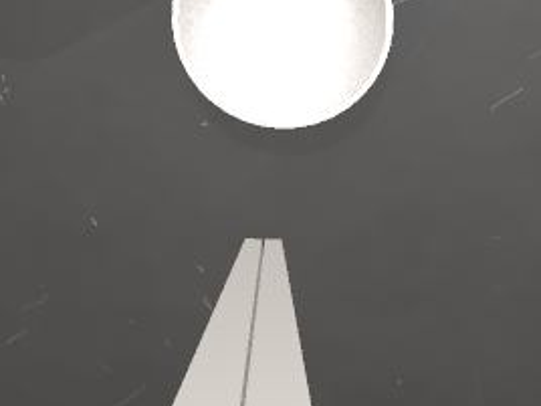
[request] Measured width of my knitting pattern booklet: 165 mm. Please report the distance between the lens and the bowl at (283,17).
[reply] 345 mm.
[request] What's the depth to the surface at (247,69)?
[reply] 359 mm.
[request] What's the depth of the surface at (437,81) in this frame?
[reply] 360 mm.
